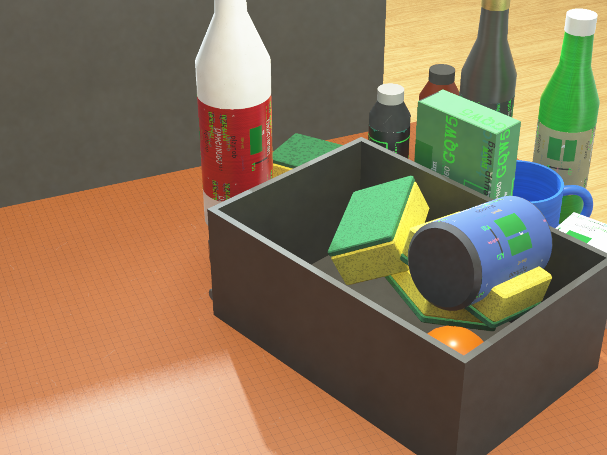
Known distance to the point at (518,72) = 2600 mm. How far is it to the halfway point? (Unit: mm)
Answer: Going by the figure you gave, it's 1300 mm.
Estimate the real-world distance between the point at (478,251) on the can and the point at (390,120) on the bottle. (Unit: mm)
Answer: The Euclidean distance from the point at (478,251) on the can to the point at (390,120) on the bottle measures 342 mm.
